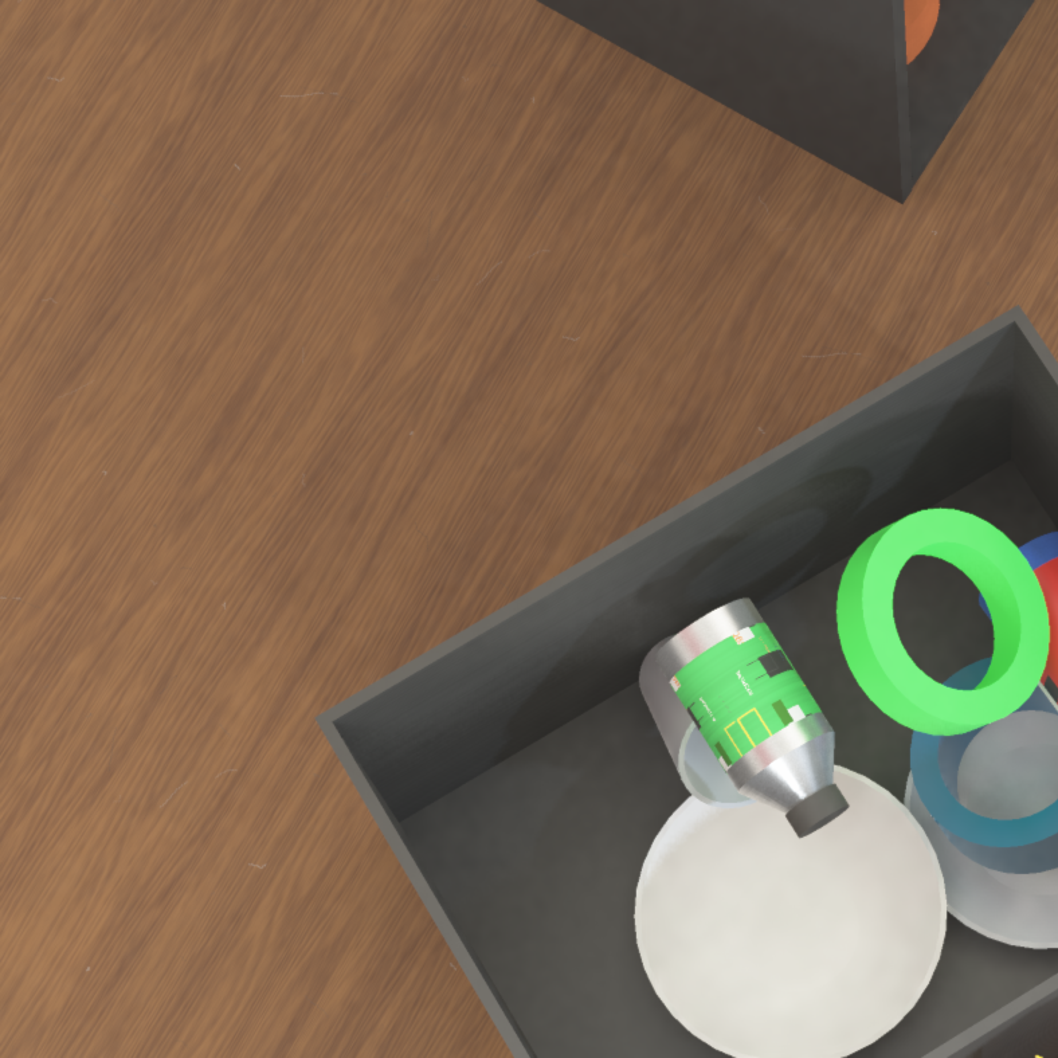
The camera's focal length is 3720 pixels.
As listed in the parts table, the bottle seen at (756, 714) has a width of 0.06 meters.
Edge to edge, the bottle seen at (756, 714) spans 0.06 meters.
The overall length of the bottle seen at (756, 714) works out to 0.13 meters.
